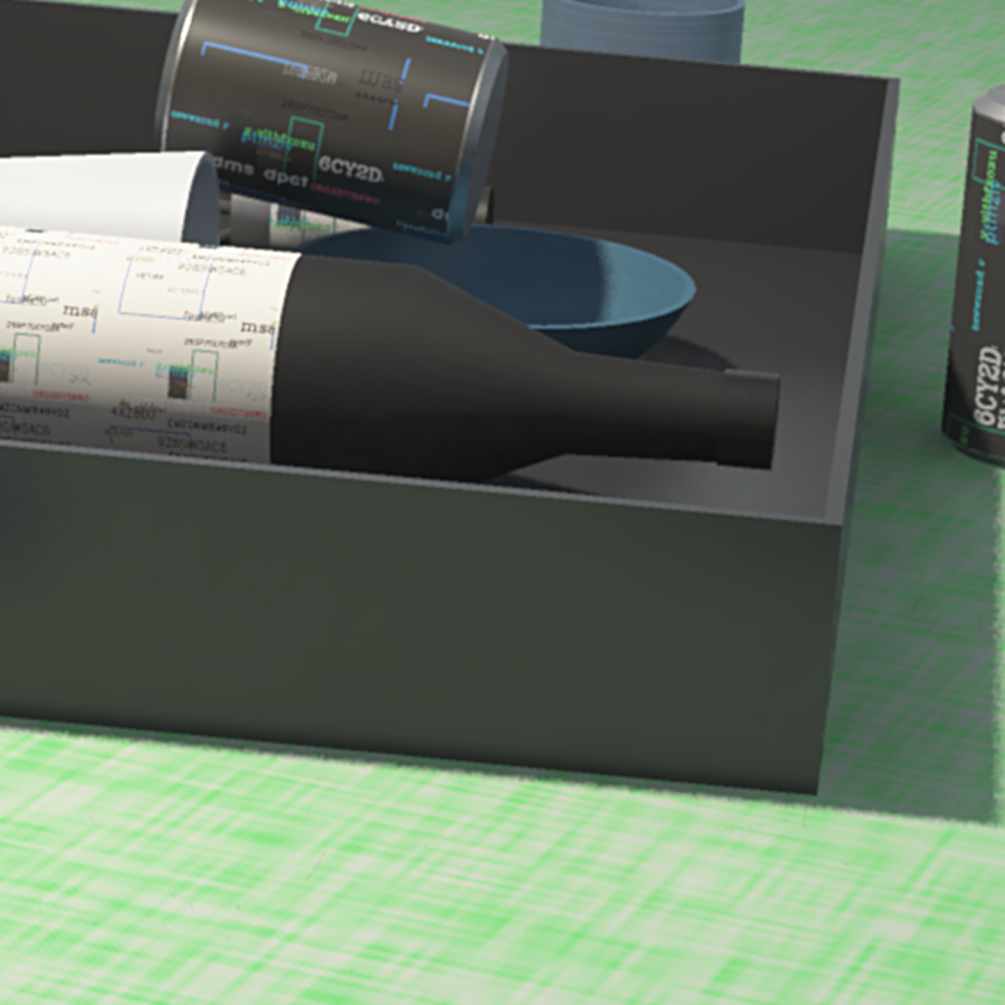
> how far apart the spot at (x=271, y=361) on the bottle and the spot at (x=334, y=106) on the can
0.18 m
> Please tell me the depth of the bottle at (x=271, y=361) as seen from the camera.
1.21 m
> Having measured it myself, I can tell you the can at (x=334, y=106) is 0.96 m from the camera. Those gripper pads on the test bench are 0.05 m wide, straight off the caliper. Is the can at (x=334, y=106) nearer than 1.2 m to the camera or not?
Yes
